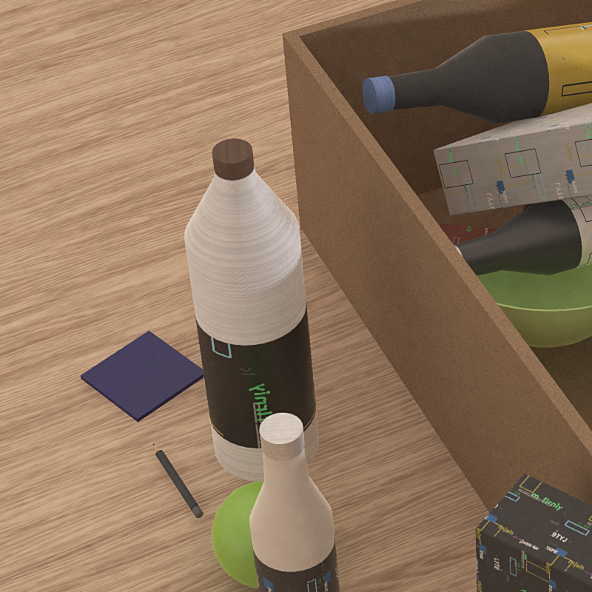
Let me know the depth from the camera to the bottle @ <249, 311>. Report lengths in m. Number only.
1.59
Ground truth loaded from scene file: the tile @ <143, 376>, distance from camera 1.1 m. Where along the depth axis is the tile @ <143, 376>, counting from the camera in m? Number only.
1.1
